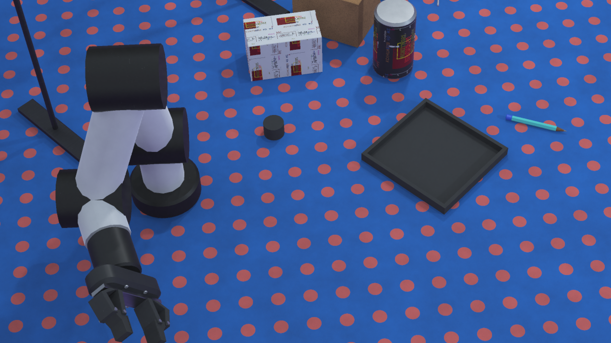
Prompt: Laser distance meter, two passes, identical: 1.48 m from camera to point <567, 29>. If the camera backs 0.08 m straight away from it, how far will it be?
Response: 1.56 m

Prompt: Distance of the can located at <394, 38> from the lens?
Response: roughly 1.37 m

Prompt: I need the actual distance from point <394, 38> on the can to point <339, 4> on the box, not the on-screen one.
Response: roughly 0.1 m

